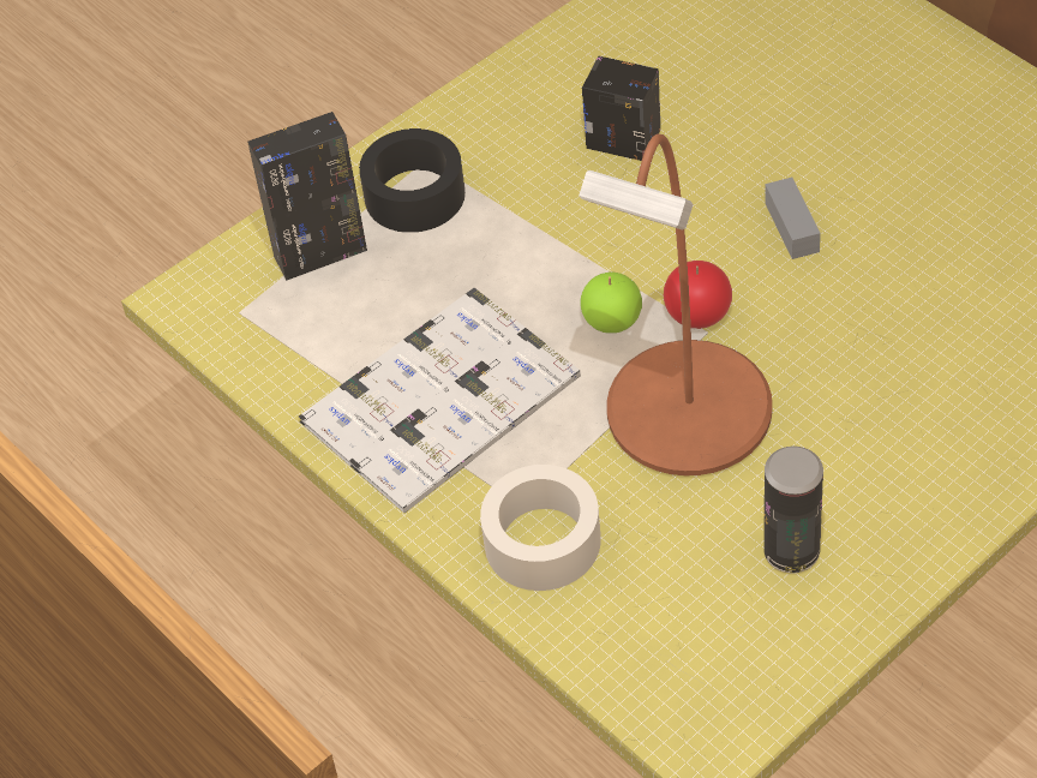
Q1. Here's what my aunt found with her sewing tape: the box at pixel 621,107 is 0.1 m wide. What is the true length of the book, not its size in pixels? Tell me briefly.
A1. The true length of the book, not its pixel size, is 0.27 m.

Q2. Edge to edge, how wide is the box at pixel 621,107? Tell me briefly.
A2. In reality, the box at pixel 621,107 is 0.1 m wide.

